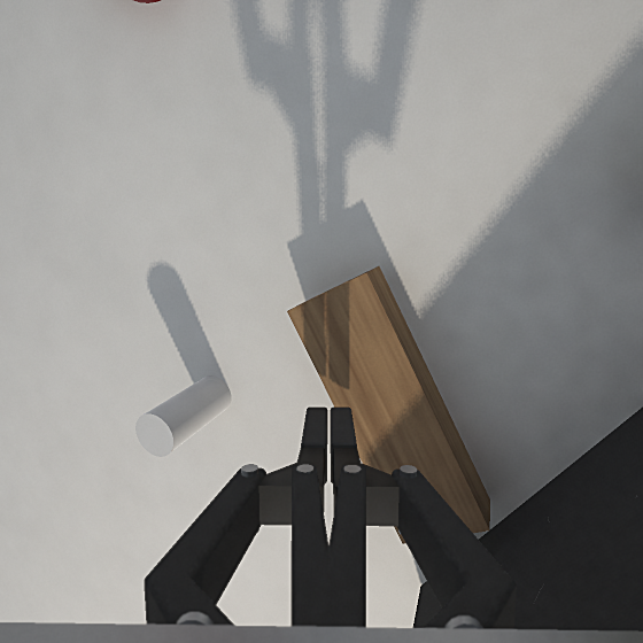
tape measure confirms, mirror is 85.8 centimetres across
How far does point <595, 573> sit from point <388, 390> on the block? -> 8.6 centimetres.
